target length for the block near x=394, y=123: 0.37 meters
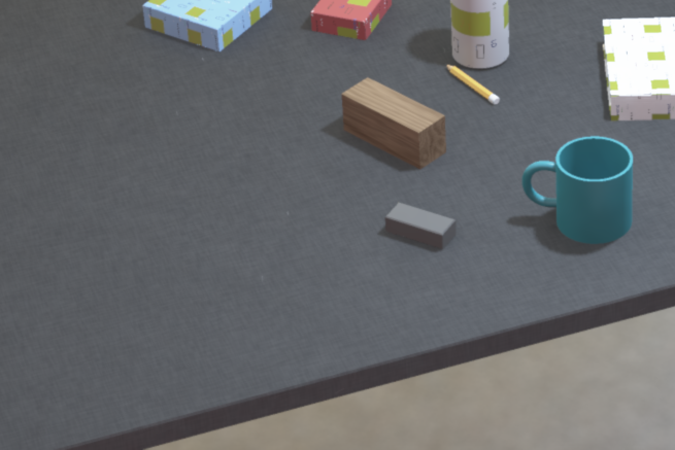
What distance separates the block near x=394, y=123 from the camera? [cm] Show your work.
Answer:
True size ~ 13.0 cm
Endpoints: (342, 97), (445, 148)
Size in the image = sqrt((445 - 342)**2 + (148 - 97)**2) = 115 px
Focal length ~ 2500 px
Depth = focal length * true size / size in the image = 2500 * 13.0 / 115 = 282.6 cm
